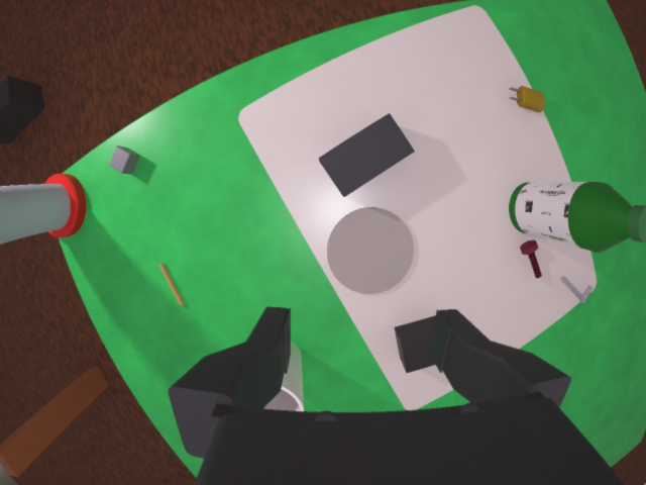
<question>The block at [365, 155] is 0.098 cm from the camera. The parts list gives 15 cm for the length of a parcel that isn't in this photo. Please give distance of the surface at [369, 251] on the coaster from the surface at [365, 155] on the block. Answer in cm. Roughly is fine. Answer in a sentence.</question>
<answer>The distance is about 11 cm.</answer>
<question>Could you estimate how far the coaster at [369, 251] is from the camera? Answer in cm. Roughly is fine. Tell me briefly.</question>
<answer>About 35 cm from the camera.</answer>
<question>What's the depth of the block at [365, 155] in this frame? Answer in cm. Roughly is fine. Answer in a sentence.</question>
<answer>It looks closer to 30 cm, so I'd double-check that 0.098 cm.</answer>
